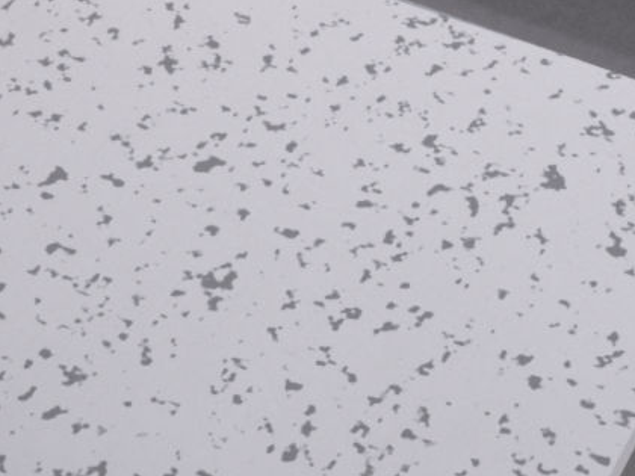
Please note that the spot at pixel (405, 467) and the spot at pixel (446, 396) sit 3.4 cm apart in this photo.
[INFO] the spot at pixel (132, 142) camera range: 79 cm
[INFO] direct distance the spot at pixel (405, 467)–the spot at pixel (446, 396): 3.4 cm
